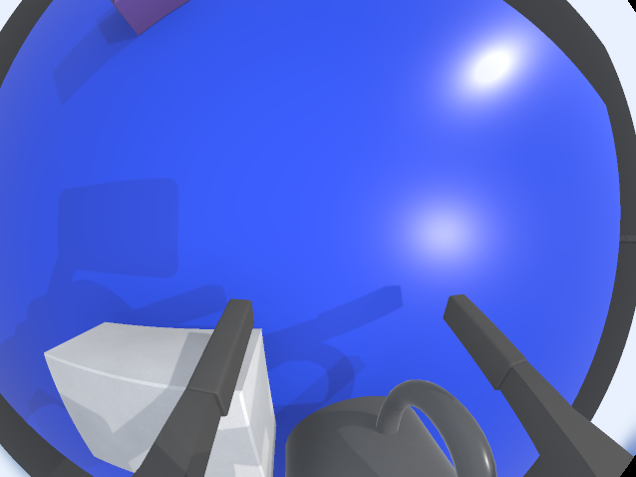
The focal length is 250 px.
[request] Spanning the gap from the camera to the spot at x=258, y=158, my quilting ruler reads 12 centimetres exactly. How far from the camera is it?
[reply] 12 centimetres
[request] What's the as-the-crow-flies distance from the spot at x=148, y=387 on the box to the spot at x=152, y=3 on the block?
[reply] 22.6 centimetres
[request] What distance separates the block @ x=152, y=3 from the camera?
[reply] 8.8 centimetres
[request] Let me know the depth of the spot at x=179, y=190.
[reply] 11.6 centimetres
